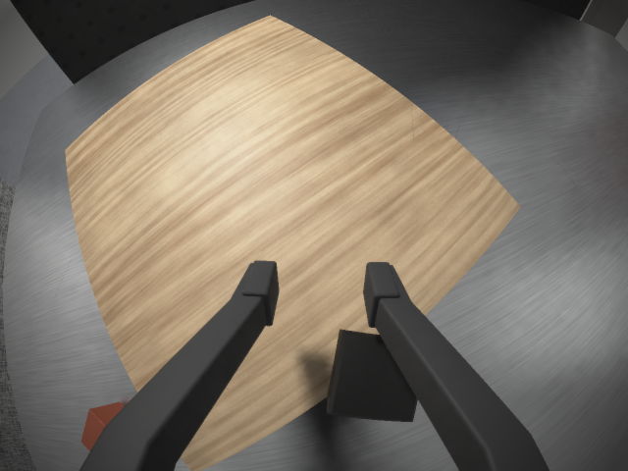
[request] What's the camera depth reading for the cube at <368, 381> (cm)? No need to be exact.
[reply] 9
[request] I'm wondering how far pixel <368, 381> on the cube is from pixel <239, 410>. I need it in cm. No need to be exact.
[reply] 7
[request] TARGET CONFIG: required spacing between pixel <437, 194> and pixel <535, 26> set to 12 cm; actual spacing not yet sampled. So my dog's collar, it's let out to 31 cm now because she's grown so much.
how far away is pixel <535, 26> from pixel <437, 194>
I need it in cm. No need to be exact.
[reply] 41
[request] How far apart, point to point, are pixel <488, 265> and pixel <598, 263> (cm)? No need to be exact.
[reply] 11
